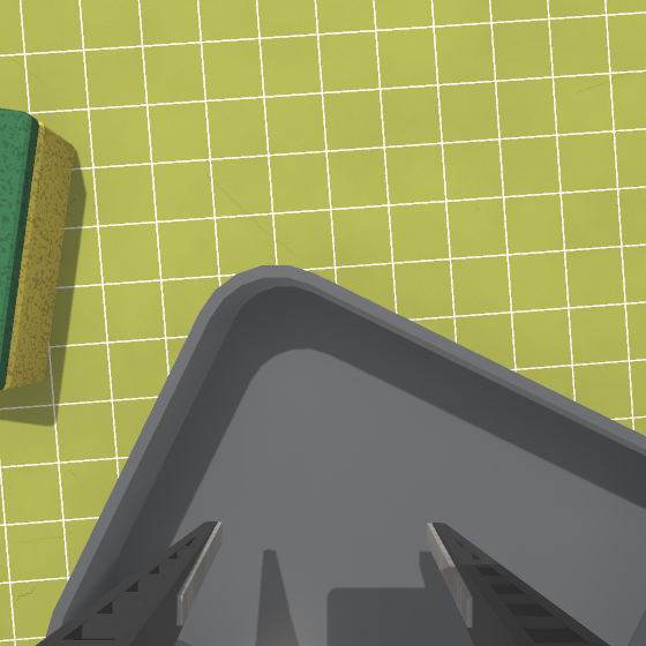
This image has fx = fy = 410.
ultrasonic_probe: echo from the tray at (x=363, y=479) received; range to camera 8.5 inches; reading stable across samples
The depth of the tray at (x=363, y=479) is 8.5 inches.
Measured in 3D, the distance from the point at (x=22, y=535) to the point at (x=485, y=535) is 9.6 inches.
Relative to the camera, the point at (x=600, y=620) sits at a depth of 8.6 inches.
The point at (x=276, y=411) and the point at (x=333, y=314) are 2.3 inches apart.
